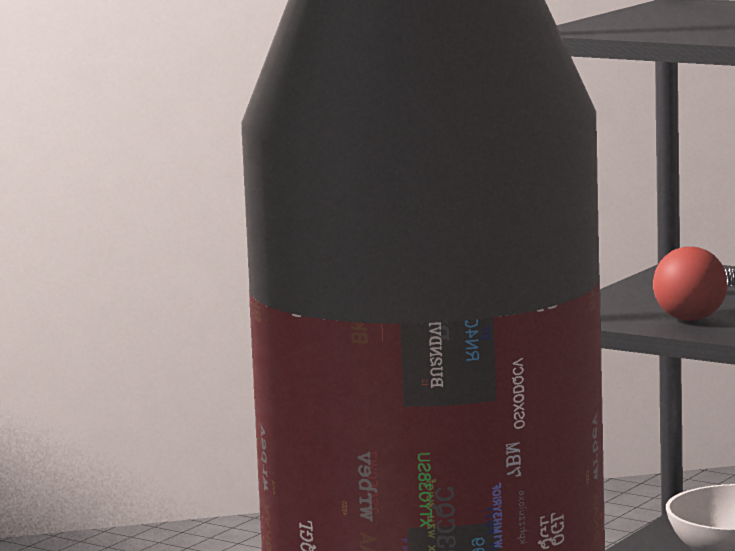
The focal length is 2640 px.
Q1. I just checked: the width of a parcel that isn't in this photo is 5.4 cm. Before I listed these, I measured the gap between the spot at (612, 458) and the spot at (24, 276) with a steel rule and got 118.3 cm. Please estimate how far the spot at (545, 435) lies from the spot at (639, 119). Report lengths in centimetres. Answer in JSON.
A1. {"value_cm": 426}

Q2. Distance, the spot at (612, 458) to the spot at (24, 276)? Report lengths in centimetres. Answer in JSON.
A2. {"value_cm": 118.3}

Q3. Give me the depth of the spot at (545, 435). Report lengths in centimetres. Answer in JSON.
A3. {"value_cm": 71.9}

